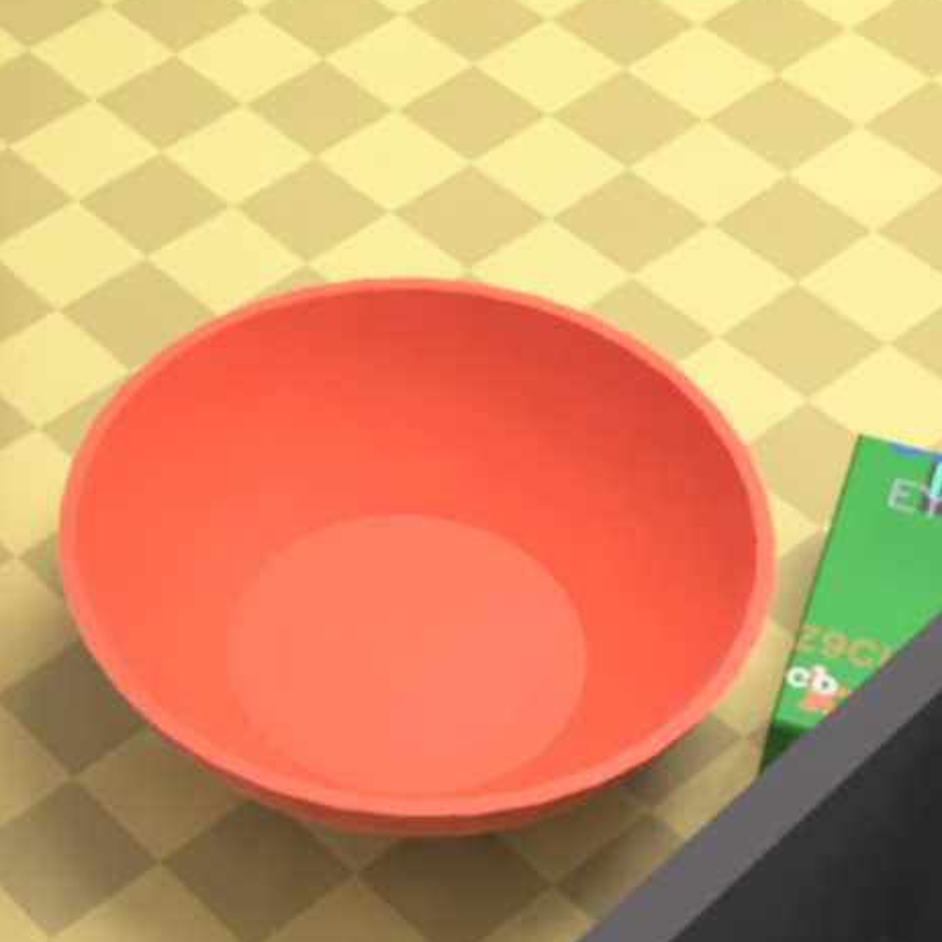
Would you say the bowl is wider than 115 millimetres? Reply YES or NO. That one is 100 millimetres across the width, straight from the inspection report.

NO.

